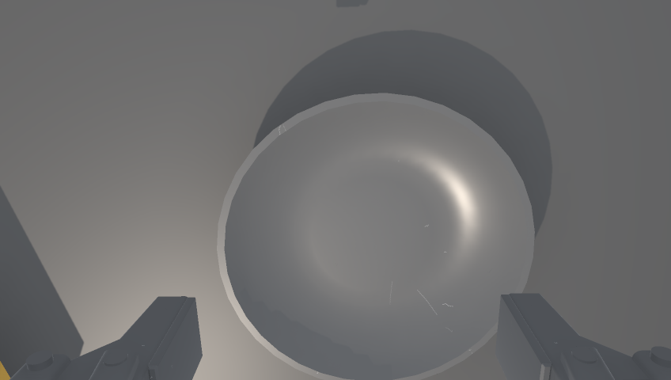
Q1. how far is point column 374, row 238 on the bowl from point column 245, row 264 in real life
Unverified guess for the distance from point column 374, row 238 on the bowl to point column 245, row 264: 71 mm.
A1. Straight line: 56 mm.

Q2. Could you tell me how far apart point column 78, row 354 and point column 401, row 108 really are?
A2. The distance is about 192 mm.

